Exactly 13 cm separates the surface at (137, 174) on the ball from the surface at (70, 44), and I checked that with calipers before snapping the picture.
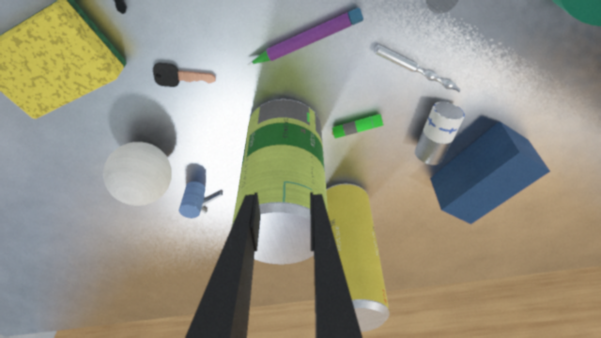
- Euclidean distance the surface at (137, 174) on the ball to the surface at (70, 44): 13 cm
